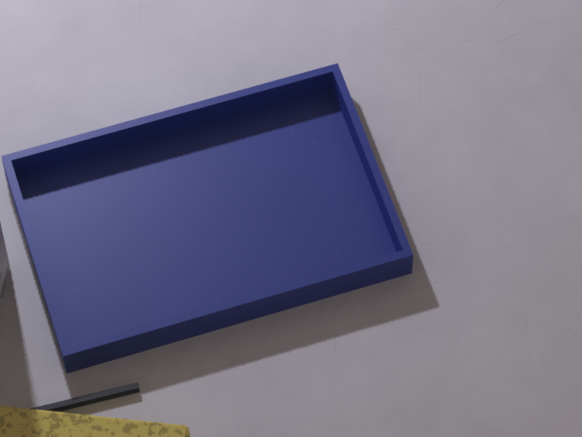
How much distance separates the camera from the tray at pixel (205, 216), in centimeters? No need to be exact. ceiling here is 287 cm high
146 cm
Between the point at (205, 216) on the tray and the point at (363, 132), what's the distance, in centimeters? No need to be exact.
10 cm
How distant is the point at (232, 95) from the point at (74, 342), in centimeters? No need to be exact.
18 cm
